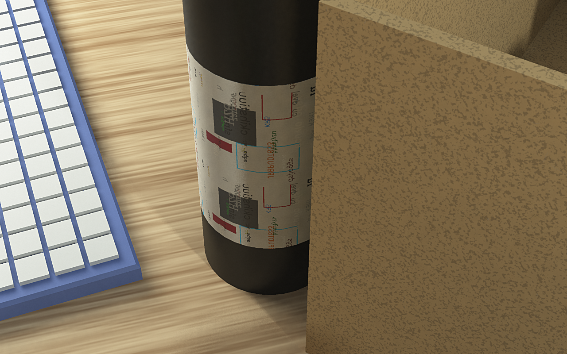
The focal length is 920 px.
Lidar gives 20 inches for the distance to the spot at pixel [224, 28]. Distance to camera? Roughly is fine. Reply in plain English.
According to the information above, 20 inches.
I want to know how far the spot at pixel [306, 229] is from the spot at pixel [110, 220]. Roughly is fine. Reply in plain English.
I get 6 inches.
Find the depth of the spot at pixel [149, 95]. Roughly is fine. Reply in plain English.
33 inches from the camera.
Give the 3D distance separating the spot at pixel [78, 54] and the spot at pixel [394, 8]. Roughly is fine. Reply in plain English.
18 inches
